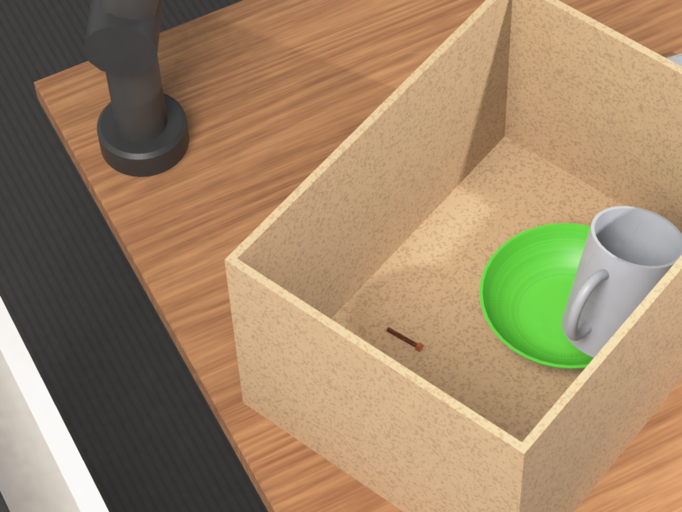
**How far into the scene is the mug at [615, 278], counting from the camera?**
1.72m.

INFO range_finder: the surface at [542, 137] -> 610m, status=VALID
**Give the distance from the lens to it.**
I think there's been a mix-up: it looks like 1.96m, not 610m.

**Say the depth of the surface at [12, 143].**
2.96m.

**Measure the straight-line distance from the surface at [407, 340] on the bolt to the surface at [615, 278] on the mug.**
0.23m.

